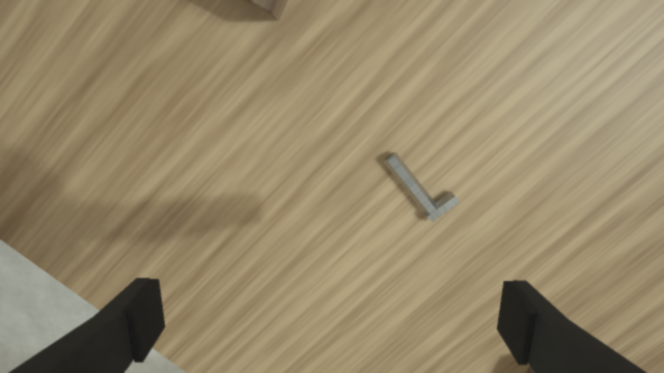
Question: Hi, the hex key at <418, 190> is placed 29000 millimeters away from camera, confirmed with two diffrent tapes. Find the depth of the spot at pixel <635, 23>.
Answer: 189 millimeters

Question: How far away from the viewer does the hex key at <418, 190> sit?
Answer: That 29000 millimeters doesn't fit this picture. I'd estimate 203 millimeters.

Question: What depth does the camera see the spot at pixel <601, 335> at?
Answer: 238 millimeters

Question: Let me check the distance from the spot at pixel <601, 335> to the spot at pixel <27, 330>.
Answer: 1340 millimeters

